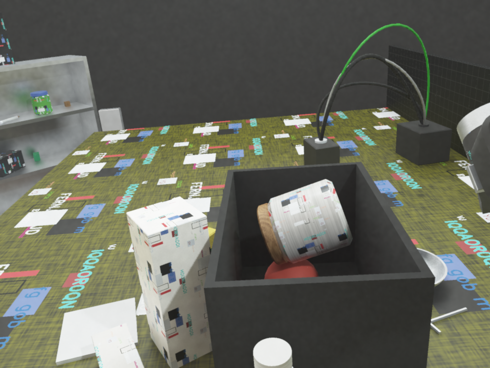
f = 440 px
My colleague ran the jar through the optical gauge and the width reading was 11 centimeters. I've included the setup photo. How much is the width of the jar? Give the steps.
True size = 11.0 cm (given)
There's nothing to calculate: the width is 11.0 cm.
